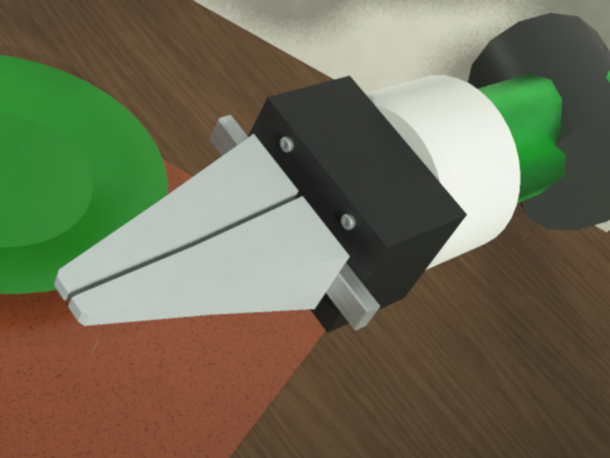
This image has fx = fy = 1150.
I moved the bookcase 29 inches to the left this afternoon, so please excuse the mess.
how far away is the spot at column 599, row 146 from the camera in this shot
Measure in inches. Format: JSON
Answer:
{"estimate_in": 17.3}
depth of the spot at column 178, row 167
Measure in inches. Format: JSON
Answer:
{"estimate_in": 27.4}
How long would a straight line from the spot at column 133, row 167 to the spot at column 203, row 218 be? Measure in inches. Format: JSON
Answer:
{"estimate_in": 12.7}
